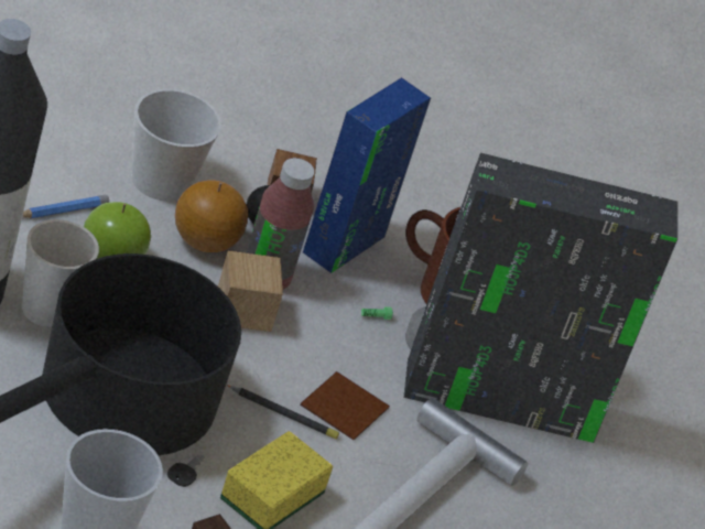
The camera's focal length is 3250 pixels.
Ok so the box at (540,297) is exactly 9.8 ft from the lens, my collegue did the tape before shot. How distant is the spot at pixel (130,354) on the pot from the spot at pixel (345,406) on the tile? 0.7 ft
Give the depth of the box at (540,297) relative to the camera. 9.8 ft
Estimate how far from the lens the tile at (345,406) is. 10 ft
